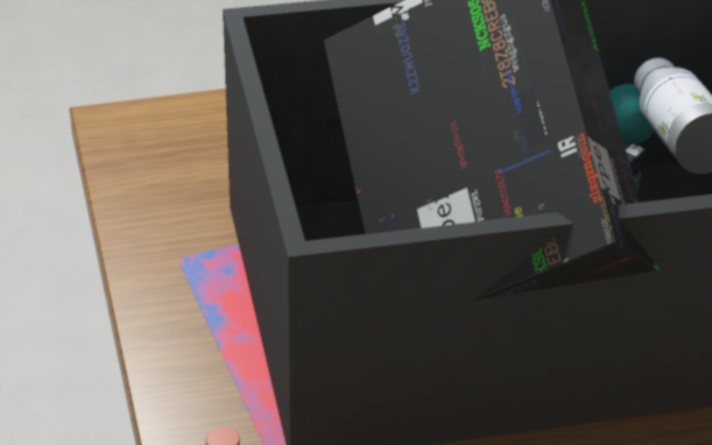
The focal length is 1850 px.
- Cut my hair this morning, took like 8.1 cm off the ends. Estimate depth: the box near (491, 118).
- 111.9 cm
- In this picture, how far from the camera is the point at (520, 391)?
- 115.2 cm
